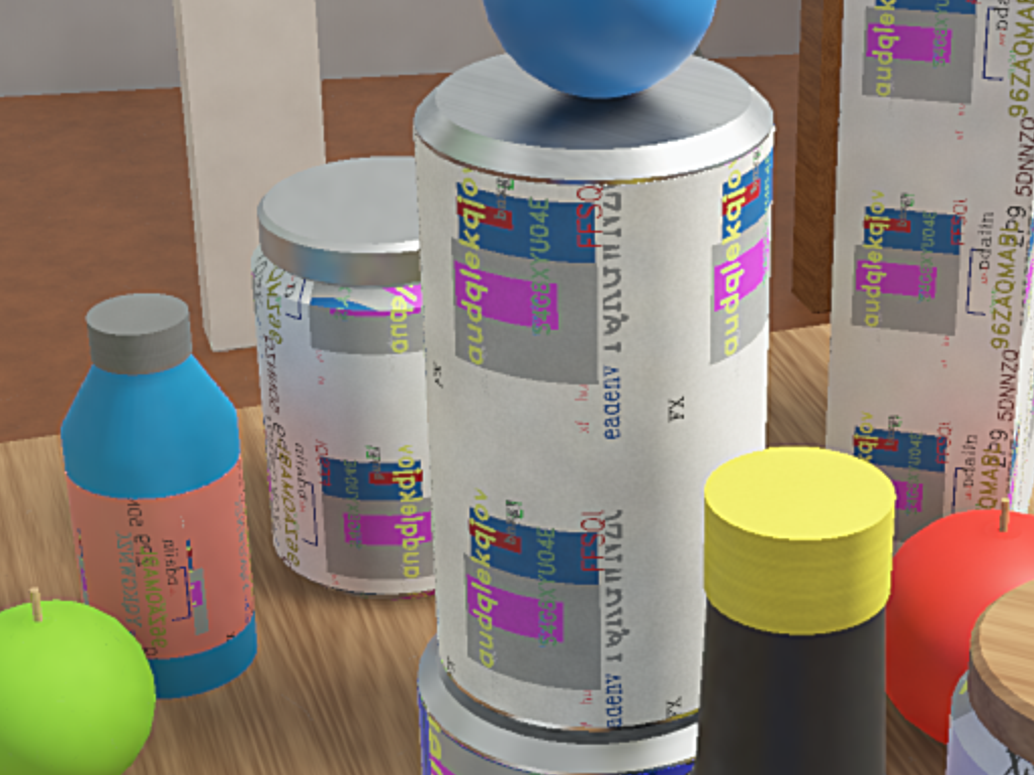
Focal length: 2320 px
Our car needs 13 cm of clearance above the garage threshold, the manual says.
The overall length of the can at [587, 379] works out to 12 cm.
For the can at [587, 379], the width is 6 cm.
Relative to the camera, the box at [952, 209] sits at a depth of 68 cm.
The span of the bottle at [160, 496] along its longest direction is 13 cm.
